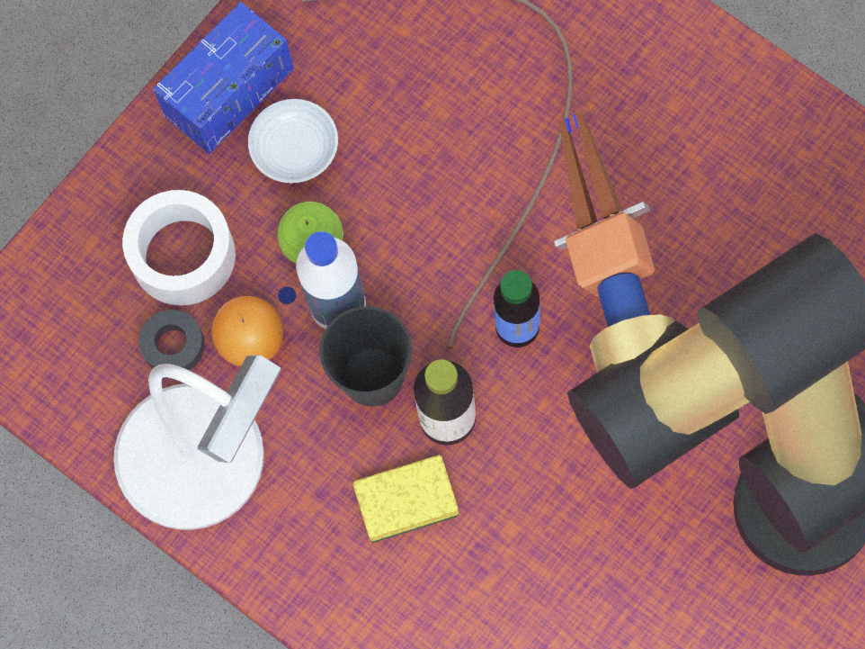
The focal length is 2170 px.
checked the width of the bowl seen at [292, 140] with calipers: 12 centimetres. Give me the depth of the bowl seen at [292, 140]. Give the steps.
Physical span ≈ 12.0 cm, as given
Opposite edges: (248, 140), (337, 140)
Apparent span = 337 - 248 = 89 px
Distance = focal length * physical span / apparent span = 2170 * 12.0 / 89 = 292.6 cm
